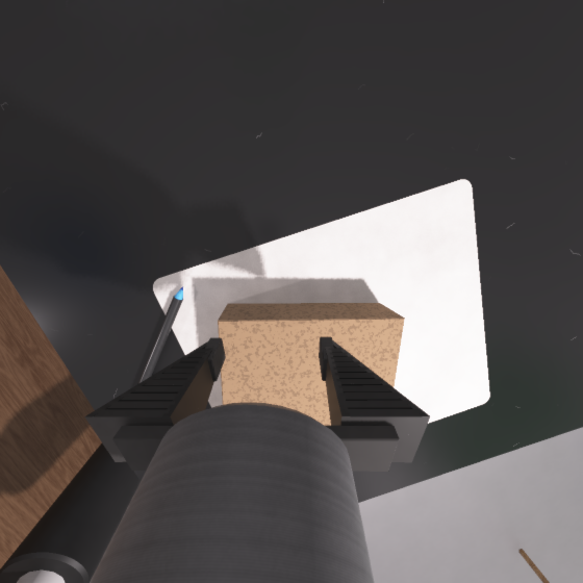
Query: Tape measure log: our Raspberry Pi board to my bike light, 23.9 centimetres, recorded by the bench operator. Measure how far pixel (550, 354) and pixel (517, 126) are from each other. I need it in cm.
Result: 25.3
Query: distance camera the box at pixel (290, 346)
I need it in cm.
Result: 17.9
